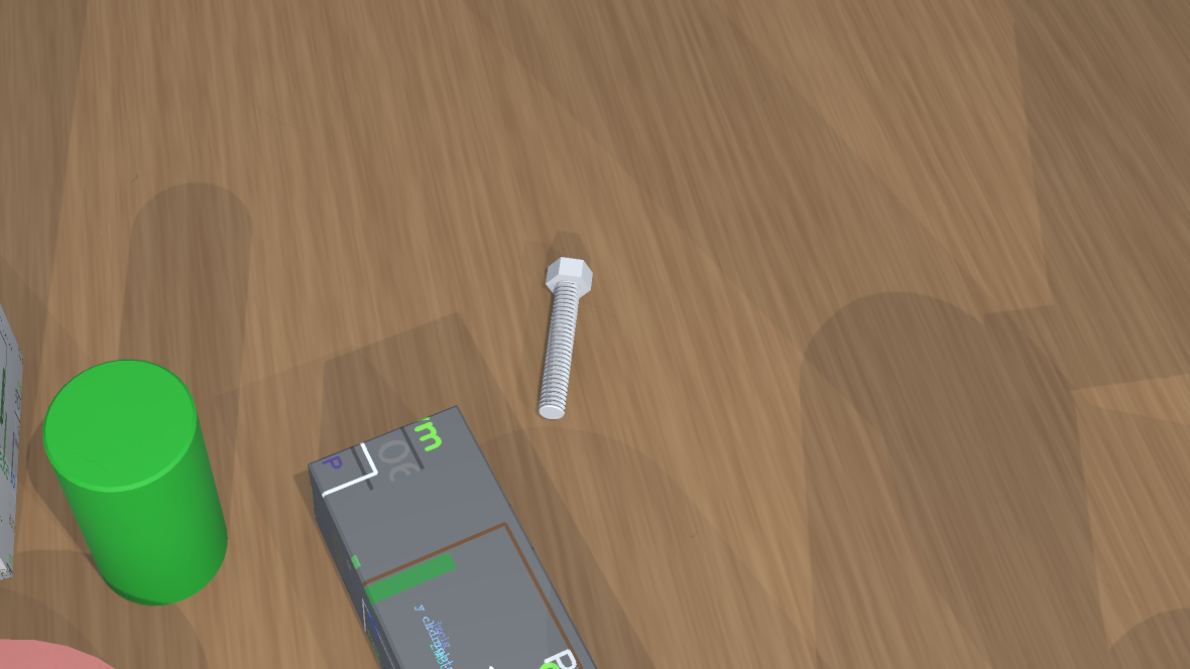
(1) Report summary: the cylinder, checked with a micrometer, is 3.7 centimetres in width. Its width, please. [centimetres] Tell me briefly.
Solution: The stated value is 3.7 centimetres.
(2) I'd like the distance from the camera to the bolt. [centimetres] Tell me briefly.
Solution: It's 46.8 centimetres away.
